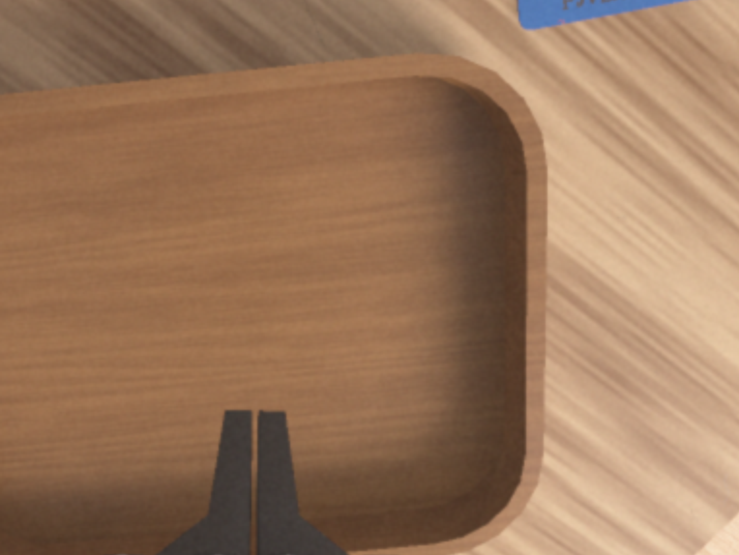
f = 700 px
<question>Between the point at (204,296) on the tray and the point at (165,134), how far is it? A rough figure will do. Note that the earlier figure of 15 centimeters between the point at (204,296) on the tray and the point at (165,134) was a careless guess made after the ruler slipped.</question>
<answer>roughly 5 centimeters</answer>
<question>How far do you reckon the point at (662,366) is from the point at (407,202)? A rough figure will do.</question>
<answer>Estimated: 10 centimeters.</answer>
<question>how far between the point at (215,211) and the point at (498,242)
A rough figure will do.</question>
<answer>They're about 8 centimeters apart.</answer>
